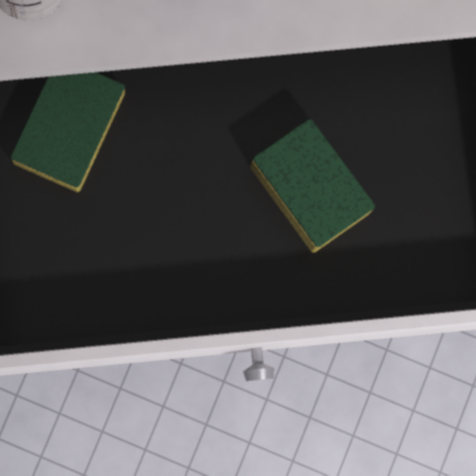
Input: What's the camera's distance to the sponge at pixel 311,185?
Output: 1.22 m from the camera.
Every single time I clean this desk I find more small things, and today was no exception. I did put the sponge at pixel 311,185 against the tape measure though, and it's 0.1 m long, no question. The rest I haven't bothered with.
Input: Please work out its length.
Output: 0.1 m, as you mentioned.
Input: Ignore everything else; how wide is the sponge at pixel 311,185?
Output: 0.07 m
